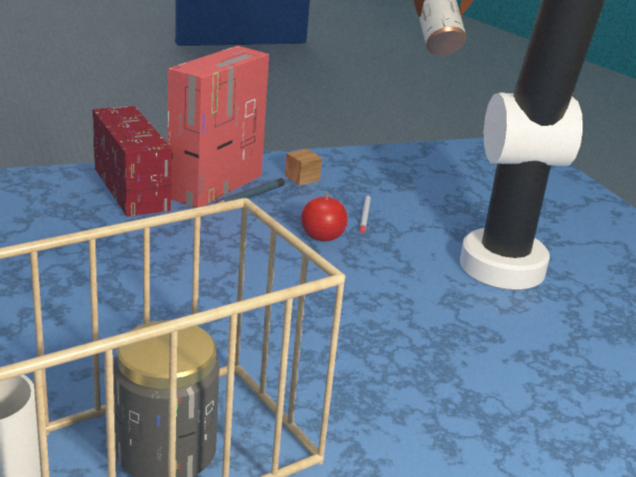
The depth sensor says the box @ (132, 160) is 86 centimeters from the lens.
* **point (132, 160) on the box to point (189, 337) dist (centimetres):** 34.1
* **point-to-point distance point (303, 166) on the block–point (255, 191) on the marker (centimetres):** 6.6
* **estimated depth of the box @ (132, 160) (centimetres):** 86
